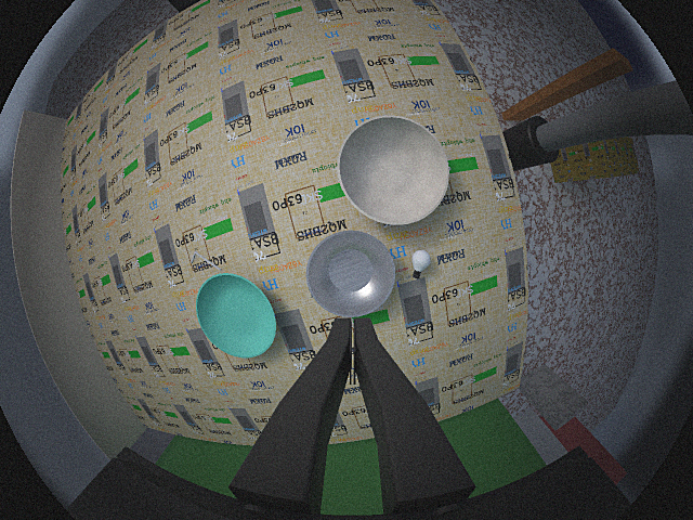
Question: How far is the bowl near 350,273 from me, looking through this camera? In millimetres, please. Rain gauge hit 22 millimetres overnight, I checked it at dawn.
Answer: 329 millimetres

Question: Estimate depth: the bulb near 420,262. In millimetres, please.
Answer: 304 millimetres

